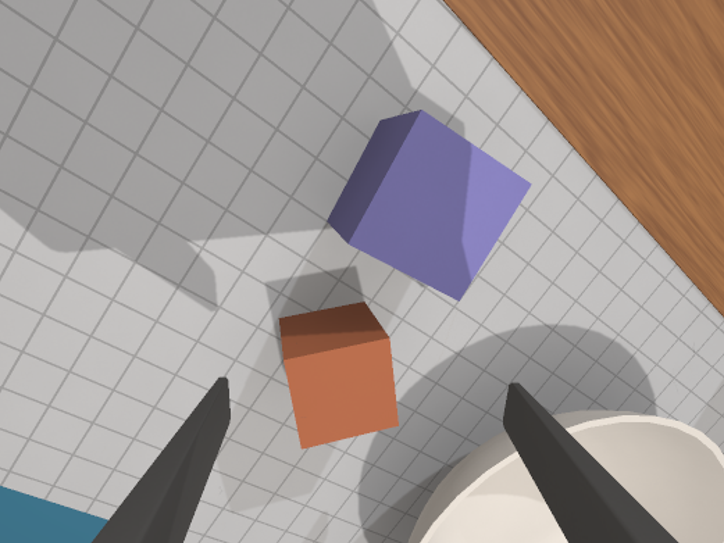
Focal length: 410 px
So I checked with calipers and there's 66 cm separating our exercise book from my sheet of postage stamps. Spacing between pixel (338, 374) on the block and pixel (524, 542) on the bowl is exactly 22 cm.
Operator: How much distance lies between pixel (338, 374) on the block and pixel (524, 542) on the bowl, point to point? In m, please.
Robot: 0.22 m
